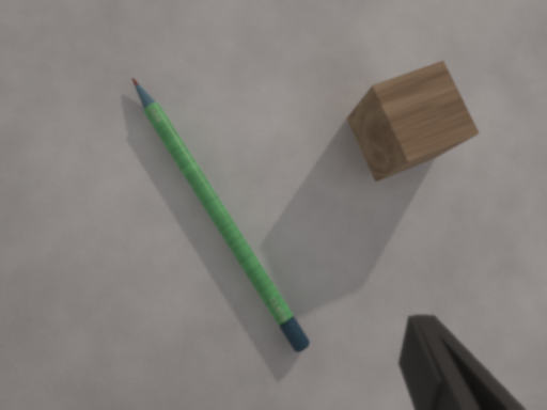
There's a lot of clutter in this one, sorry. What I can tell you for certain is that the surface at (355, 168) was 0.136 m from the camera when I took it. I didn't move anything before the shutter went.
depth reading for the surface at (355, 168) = 0.136 m.
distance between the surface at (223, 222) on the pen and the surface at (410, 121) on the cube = 0.062 m.
